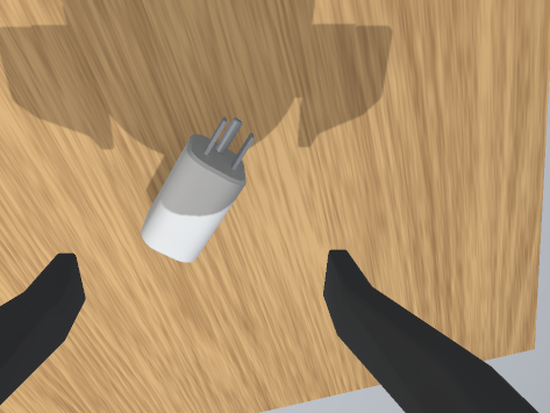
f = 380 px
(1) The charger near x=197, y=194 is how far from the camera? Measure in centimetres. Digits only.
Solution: 14.8
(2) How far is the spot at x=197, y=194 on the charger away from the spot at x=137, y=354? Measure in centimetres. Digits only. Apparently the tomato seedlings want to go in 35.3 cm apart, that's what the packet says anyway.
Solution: 13.8
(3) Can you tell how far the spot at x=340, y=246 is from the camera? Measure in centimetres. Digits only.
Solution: 21
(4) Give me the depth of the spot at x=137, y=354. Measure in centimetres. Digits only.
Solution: 23
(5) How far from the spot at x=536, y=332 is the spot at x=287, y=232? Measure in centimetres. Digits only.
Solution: 17.7
